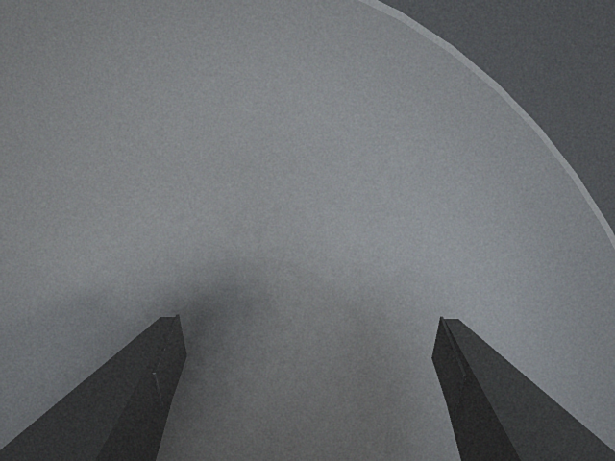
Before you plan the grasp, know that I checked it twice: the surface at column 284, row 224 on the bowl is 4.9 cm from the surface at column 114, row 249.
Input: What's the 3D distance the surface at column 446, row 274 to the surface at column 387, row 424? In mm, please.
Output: 50
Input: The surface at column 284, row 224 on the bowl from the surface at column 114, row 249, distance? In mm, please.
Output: 49
